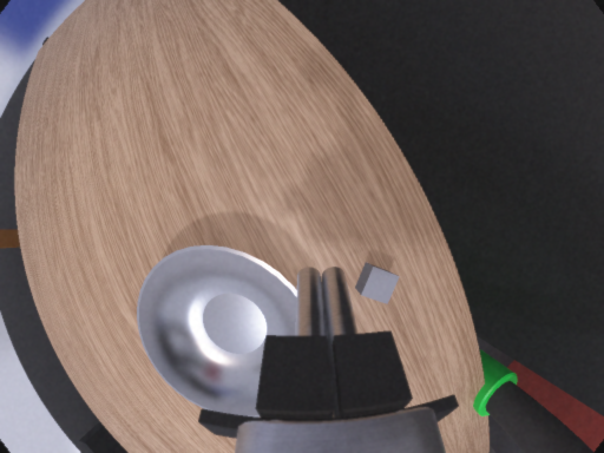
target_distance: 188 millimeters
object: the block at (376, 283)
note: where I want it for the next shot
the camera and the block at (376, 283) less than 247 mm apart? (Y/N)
Y.
